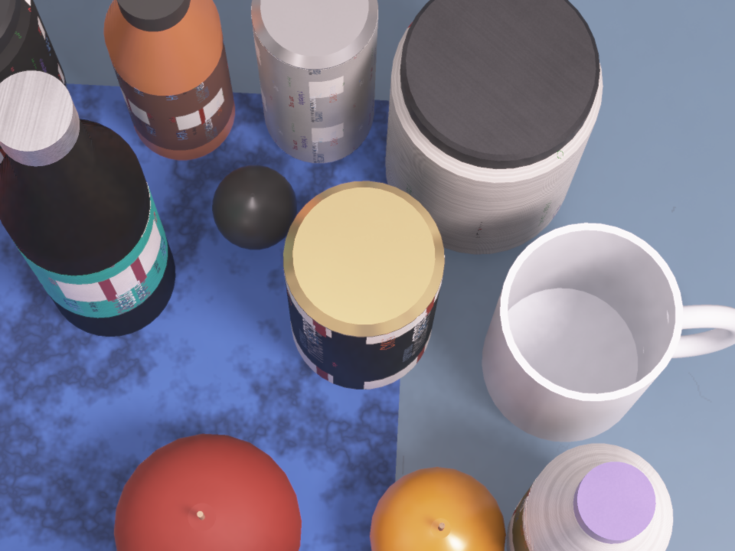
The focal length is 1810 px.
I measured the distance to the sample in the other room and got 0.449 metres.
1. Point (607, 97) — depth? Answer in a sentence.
I'd say 0.886 metres.
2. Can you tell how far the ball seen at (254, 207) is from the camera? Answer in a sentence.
It's about 0.827 metres away.
